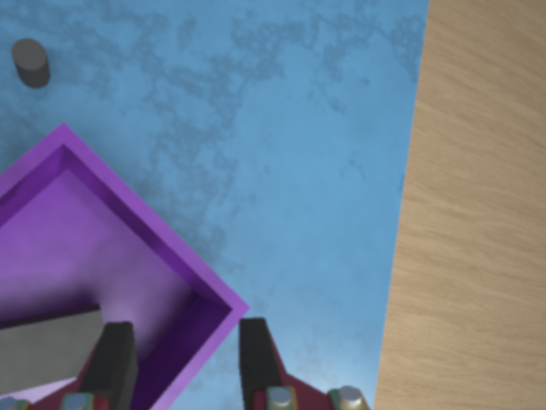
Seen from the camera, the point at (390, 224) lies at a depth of 0.3 metres.
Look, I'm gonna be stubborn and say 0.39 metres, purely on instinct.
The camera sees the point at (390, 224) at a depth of 0.3 metres.
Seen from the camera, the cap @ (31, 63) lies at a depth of 0.17 metres.
